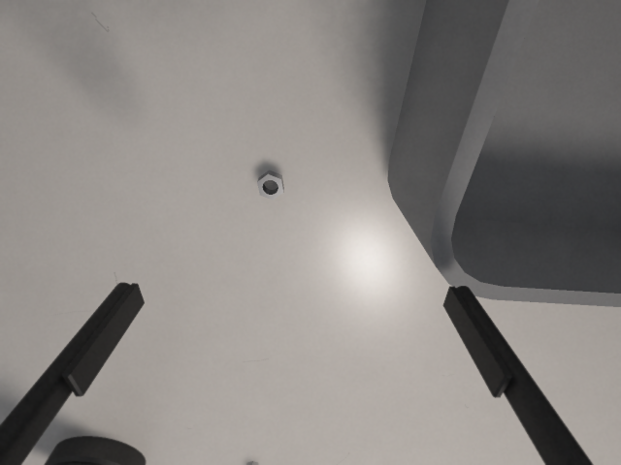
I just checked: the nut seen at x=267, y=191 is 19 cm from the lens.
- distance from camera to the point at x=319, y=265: 23 cm.
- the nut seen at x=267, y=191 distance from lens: 19 cm.
